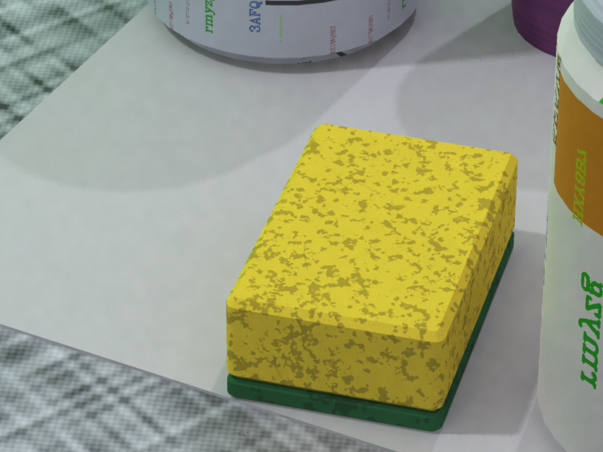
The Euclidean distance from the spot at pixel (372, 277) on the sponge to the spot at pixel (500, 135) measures 127 millimeters.
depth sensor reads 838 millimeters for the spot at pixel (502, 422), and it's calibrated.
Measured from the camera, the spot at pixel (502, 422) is 838 millimeters away.
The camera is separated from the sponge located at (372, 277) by 836 millimeters.
